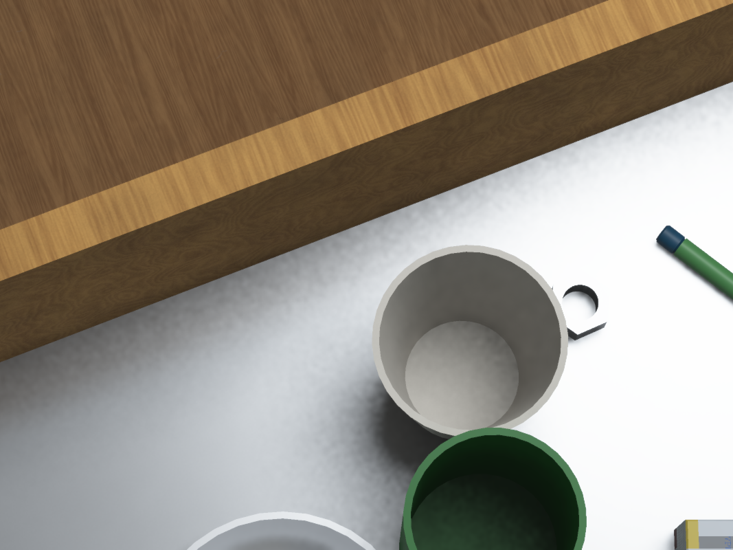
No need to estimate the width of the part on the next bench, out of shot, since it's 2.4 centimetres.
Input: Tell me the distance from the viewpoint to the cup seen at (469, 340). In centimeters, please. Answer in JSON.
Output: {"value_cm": 100.8}
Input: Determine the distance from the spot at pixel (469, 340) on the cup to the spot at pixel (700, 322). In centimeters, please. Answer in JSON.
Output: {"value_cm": 10.6}
